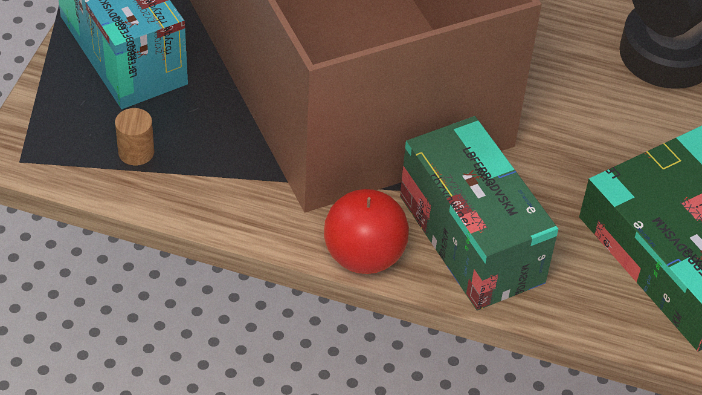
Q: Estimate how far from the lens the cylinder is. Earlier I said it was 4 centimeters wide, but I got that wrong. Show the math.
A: True size ≈ 3.0 cm
Edges: (117, 138), (152, 135)
Size in pixels = √((152 − 117)² + (138 − 135)²) = 35 px
Focal length ≈ 1580 px
Distance = focal length × true size / size in pixels = 1580 × 3.0 / 35 = 135.4 cm
